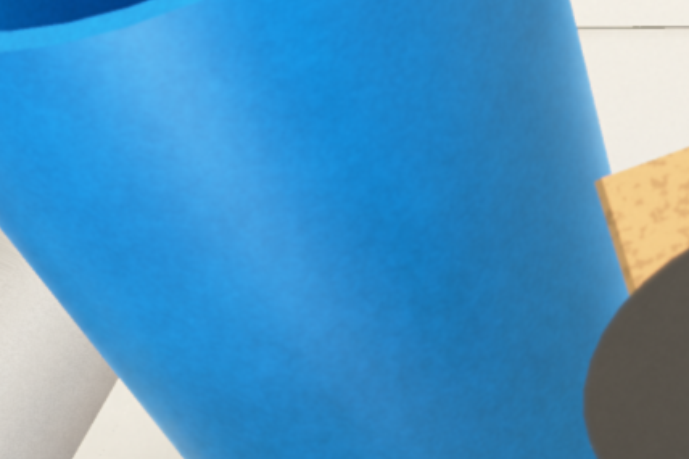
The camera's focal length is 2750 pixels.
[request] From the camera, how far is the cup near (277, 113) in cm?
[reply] 26.1 centimetres.
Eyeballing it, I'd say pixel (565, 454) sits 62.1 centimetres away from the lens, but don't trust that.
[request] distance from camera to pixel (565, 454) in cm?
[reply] 31 centimetres.
